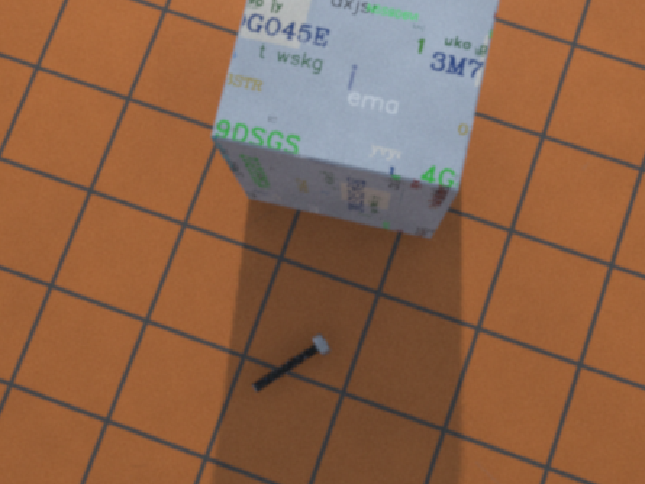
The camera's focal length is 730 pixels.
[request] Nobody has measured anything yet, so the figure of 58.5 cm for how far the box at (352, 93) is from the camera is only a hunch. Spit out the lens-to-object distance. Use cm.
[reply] 23.7 cm
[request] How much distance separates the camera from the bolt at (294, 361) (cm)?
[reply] 30.1 cm
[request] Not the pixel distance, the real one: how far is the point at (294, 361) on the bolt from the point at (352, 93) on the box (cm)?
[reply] 11.9 cm
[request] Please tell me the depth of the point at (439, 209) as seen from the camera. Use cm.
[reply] 25.9 cm
